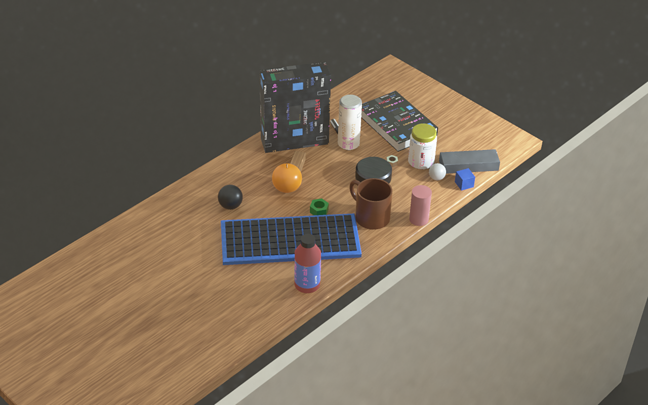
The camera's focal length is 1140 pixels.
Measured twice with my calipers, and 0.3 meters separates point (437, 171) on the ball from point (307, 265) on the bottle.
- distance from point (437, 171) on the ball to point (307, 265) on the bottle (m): 0.3
